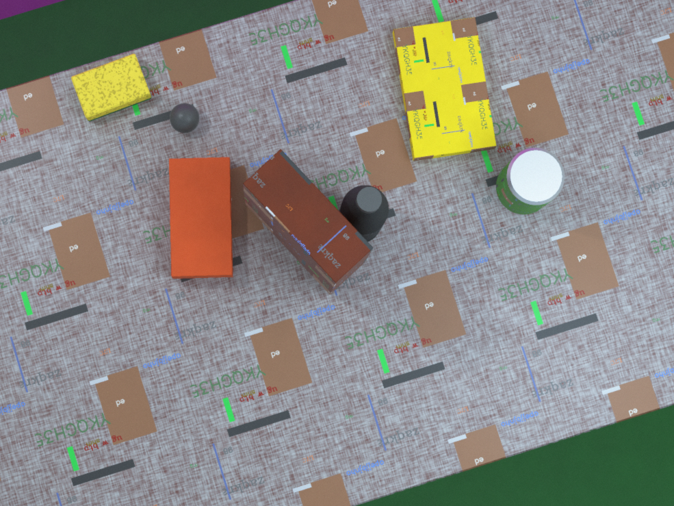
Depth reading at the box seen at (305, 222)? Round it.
2 metres
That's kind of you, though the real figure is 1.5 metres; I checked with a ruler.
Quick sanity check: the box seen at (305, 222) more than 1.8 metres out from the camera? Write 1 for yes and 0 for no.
0
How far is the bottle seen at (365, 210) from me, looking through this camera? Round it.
1.5 metres
